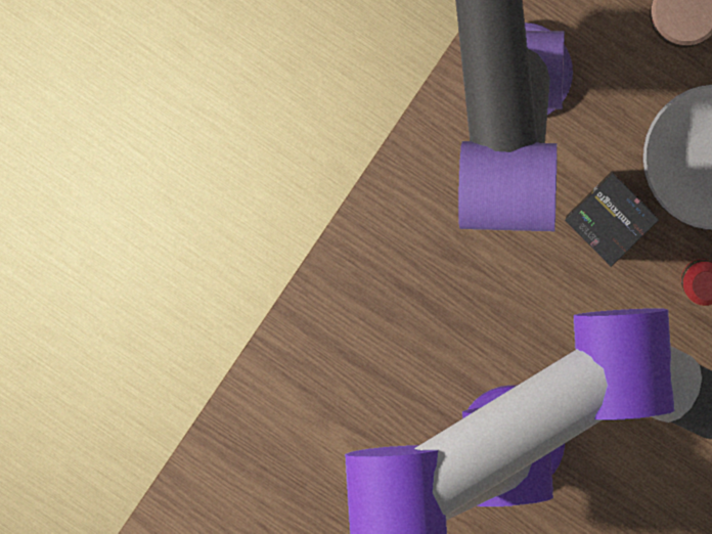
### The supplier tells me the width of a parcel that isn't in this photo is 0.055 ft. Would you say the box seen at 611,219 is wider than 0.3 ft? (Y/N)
N

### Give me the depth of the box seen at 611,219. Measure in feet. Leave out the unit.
10.3

